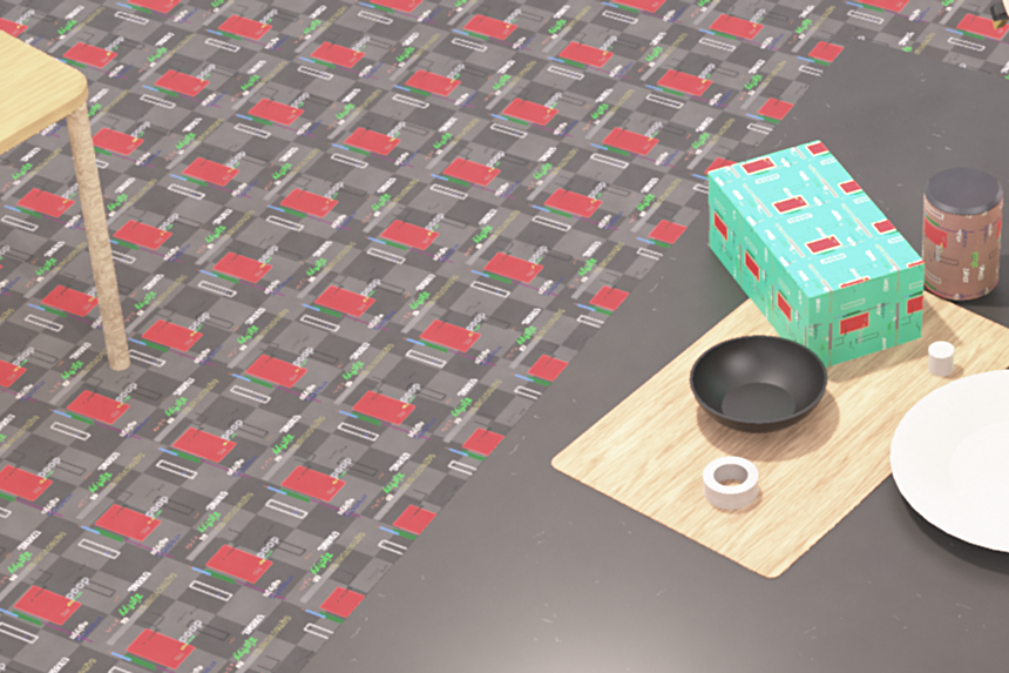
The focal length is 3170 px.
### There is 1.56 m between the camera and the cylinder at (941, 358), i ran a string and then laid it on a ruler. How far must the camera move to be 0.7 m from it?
0.86 m

